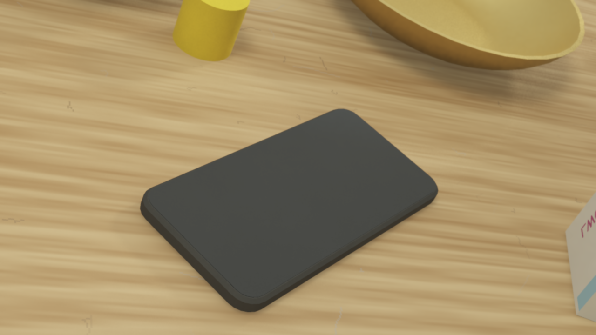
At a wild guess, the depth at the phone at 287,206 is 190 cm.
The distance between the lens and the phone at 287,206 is 40 cm.
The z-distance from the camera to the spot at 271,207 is 39 cm.
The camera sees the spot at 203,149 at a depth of 42 cm.
